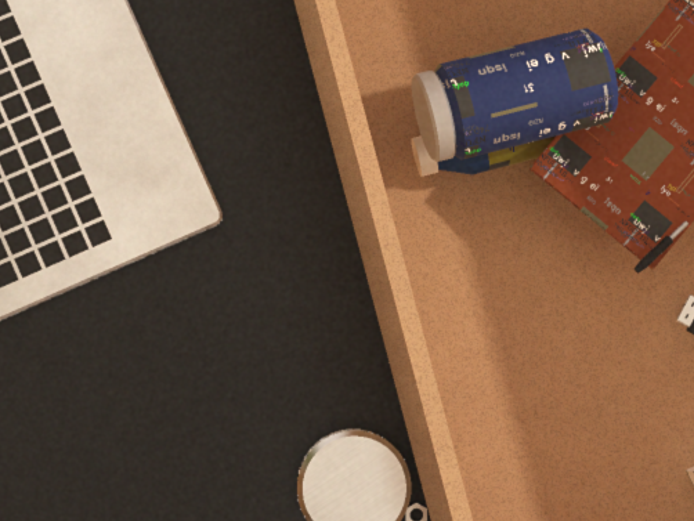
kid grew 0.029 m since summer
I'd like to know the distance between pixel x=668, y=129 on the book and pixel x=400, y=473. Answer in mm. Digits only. 323
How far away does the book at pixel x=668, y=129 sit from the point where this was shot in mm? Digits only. 1134
